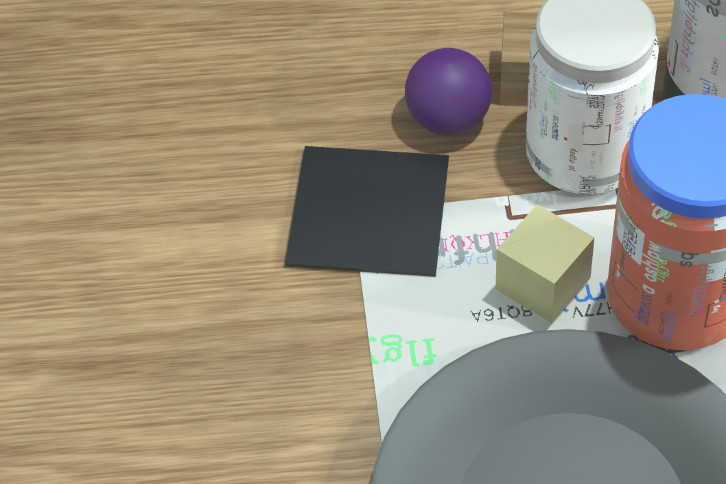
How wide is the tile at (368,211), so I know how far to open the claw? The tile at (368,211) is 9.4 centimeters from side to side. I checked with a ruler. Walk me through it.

Real size ≈ 9.4 cm (your figure)
No estimate is needed, so the answer is 9.4 cm.
